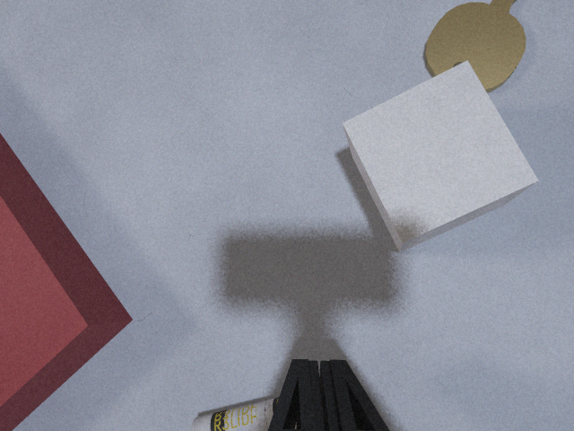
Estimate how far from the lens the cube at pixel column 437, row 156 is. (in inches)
4.4 inches
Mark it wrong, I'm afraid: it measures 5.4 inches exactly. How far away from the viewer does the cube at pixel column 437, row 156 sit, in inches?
5.4 inches
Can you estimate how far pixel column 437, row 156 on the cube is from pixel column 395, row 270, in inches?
2.1 inches
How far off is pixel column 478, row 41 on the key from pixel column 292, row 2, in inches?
3.1 inches
